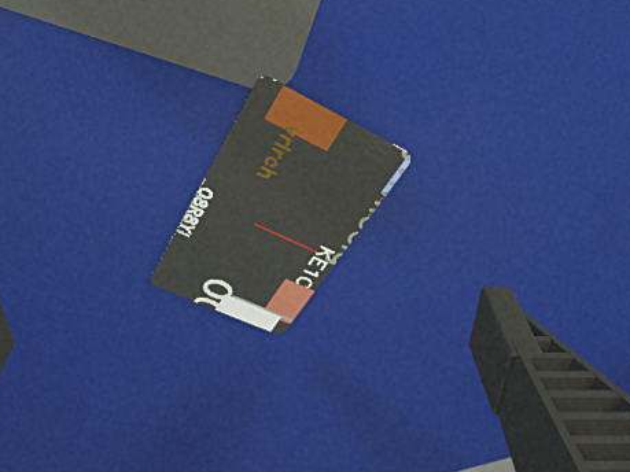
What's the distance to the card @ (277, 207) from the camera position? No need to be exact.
20 cm

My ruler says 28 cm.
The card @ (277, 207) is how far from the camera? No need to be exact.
28 cm

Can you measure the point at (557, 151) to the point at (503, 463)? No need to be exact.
175 cm

